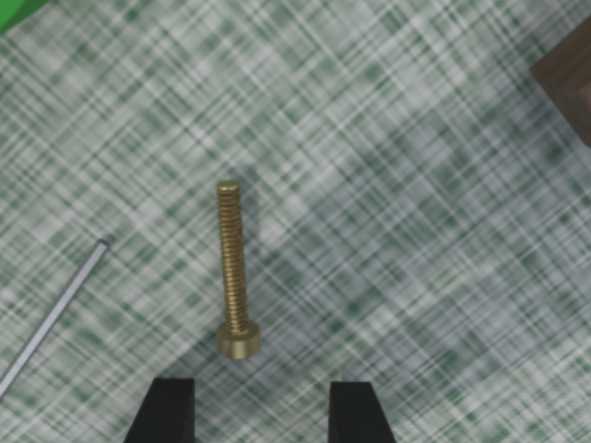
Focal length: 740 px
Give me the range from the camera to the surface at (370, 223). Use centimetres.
Roughly 16 cm

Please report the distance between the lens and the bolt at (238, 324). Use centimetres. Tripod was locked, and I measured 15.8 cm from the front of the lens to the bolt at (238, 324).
15.8 cm

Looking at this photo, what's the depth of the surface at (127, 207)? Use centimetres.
Roughly 15.2 cm

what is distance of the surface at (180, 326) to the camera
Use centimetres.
Roughly 16.4 cm

